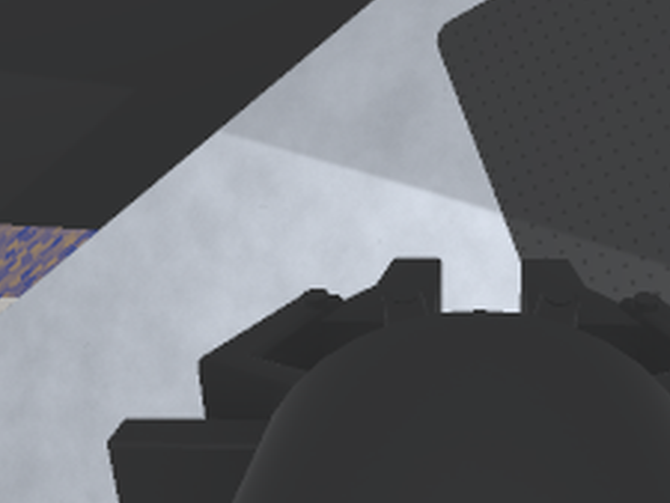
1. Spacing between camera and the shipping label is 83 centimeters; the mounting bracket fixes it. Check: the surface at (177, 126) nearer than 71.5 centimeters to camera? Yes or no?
No.
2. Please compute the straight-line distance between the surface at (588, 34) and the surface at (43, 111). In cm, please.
They're about 62.7 centimeters apart.
